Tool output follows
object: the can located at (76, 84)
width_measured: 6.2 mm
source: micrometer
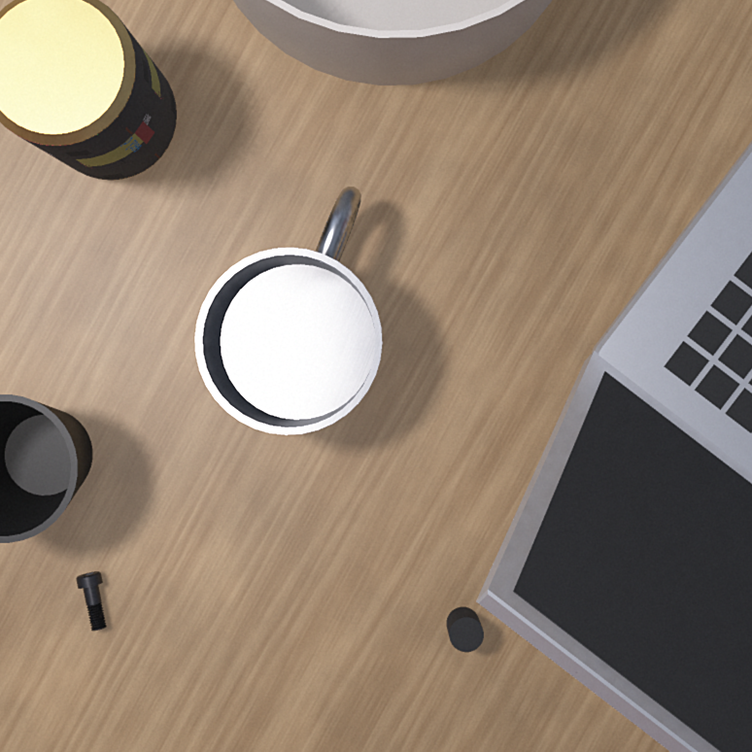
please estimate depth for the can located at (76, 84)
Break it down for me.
6.2 mm can't be right, so I'll go by the picture.
Actual size ~ 6.2 cm
Edge pixels: (25, 139), (130, 33)
Size in the image = sqrt((130 - 25)**2 + (139 - 33)**2) = 149 px
Focal length ~ 1310 px
Depth = focal length * actual size / size in the image = 1310 * 6.2 / 149 = 54.5 cm
